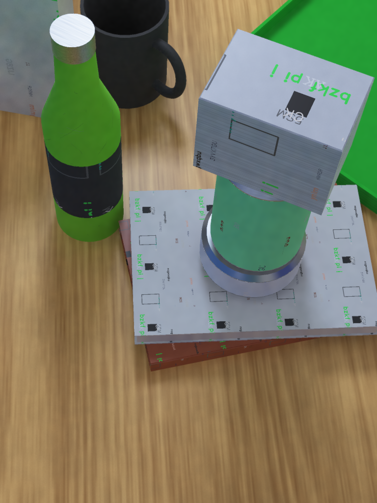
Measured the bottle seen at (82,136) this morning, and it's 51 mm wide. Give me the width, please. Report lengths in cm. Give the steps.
True span = 5.1 cm (from the question)
Answer: 5.1 cm
